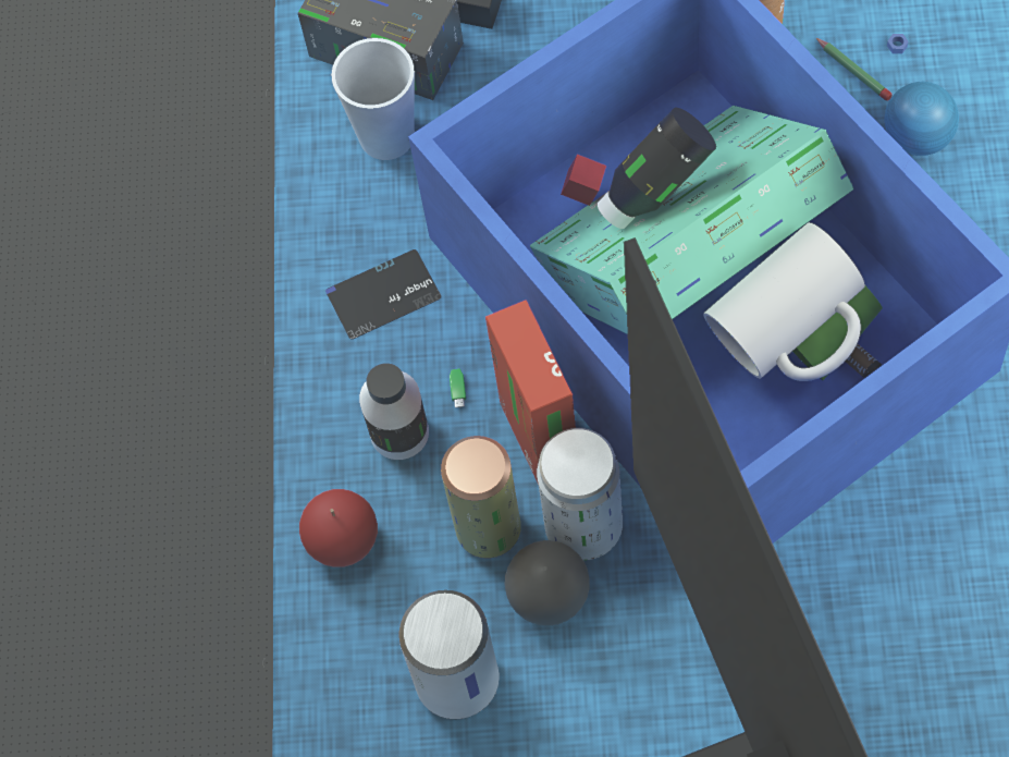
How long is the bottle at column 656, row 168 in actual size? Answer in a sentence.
The span of the bottle at column 656, row 168 along its longest direction is 11 cm.
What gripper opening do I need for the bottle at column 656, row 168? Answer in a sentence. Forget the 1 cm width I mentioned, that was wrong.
The physical width of the bottle at column 656, row 168 comes out to 5 cm.
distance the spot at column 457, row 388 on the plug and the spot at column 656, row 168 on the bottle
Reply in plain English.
Straight-line distance, the spot at column 457, row 388 on the plug to the spot at column 656, row 168 on the bottle: 26 cm.
